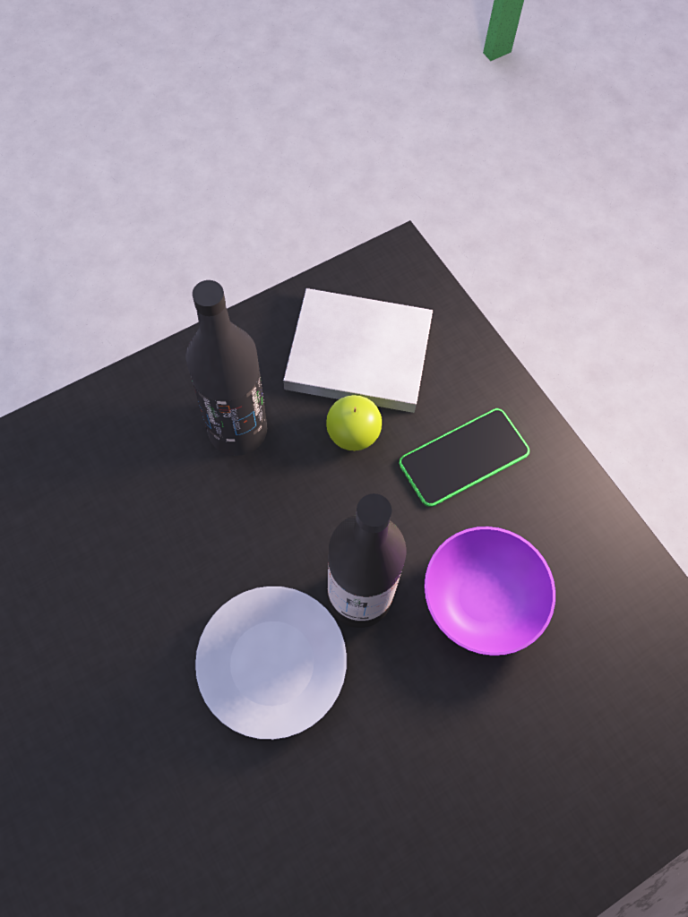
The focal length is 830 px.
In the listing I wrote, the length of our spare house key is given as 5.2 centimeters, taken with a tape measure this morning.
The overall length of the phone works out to 15.5 centimeters.
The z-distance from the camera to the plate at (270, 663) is 94.9 centimeters.
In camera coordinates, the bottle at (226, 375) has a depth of 87.4 centimeters.
